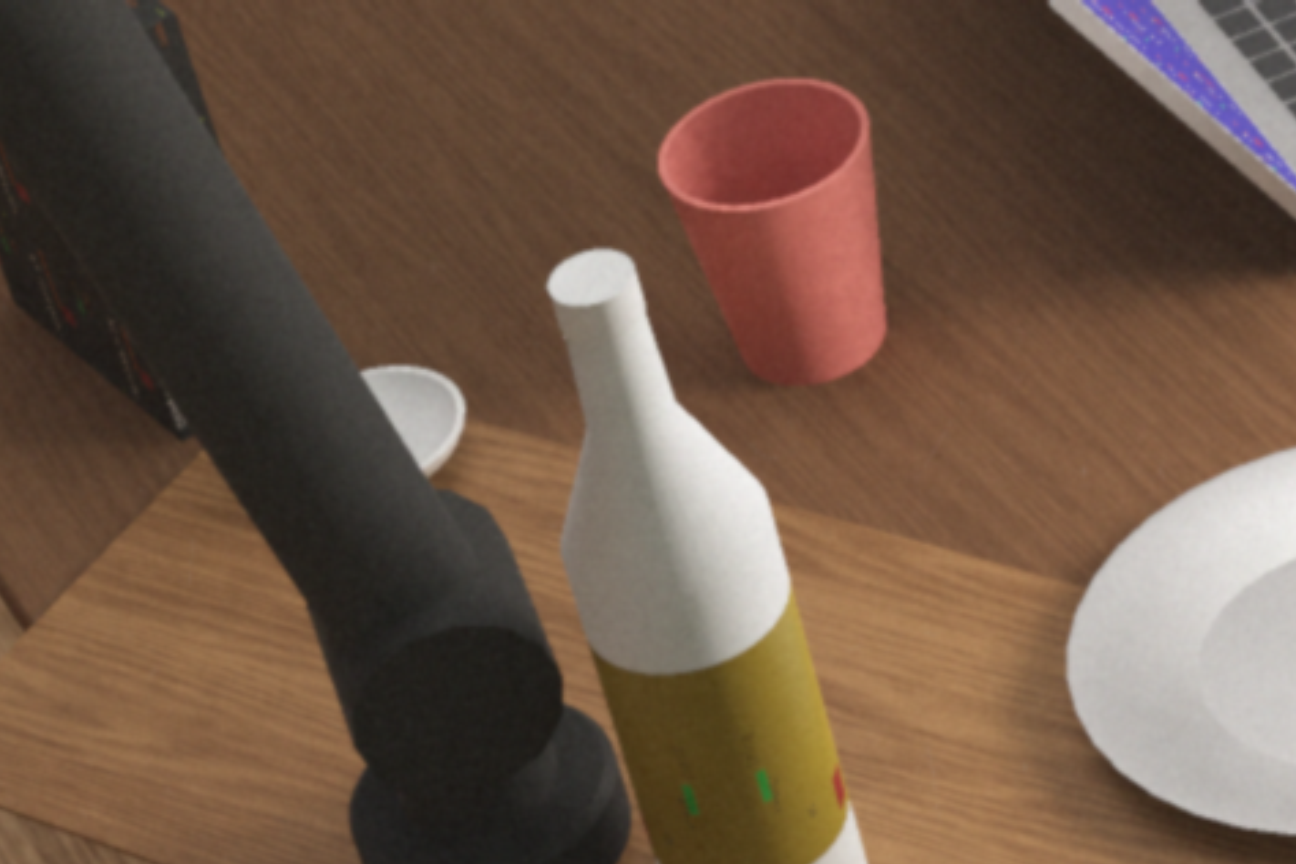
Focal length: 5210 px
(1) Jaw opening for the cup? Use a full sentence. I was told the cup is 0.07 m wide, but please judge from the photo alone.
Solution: The span of the cup from edge to edge is 0.08 m.
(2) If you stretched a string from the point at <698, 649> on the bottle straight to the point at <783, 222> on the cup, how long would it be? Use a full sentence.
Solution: Taking depth into account, the point at <698, 649> on the bottle and the point at <783, 222> on the cup are 0.34 m apart.
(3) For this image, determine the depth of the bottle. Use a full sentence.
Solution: The camera is separated from the bottle by 1.85 m.
